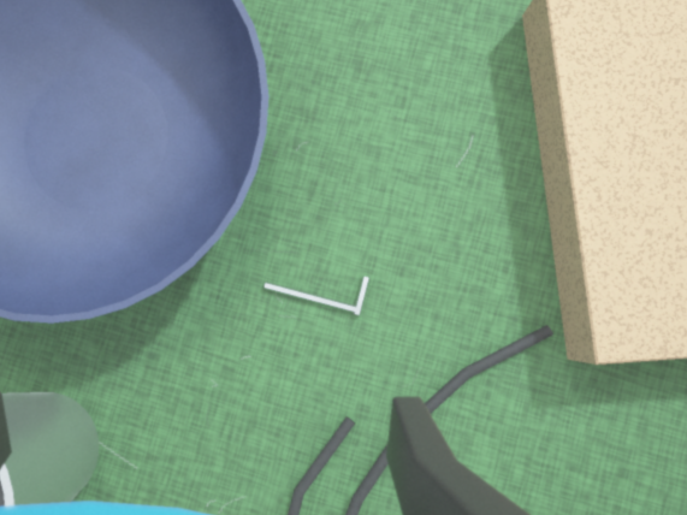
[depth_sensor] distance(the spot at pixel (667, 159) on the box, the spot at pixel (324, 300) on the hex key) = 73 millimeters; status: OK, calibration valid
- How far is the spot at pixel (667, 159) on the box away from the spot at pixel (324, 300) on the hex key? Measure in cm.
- 7.3 cm
